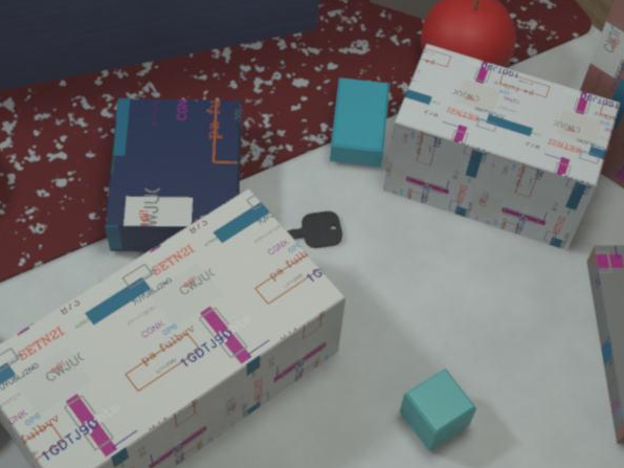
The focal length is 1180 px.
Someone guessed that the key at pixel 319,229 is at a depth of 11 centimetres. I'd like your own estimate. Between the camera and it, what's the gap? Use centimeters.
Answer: 70.2 centimetres
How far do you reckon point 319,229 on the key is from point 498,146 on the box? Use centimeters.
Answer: 11.9 centimetres
